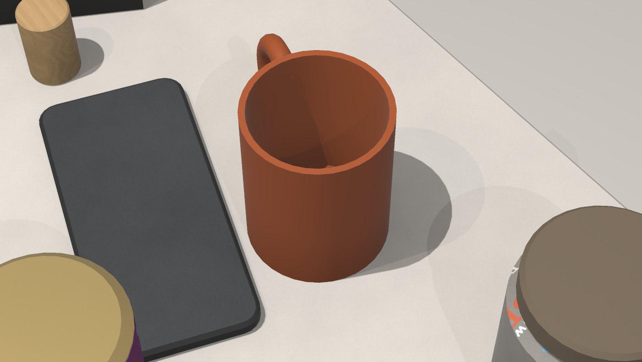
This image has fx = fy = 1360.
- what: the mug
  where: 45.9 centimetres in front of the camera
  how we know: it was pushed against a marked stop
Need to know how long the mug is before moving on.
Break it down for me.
Distance from the camera ≈ 45.9 cm, as given
Endpoints: (305, 281), (321, 50)
Span in pixels = √((321 − 305)² + (281 − 50)²) = 232 px
Physical span = distance from the camera × span in pixels ÷ focal length = 45.9 × 232 ÷ 1360 = 7.8 cm
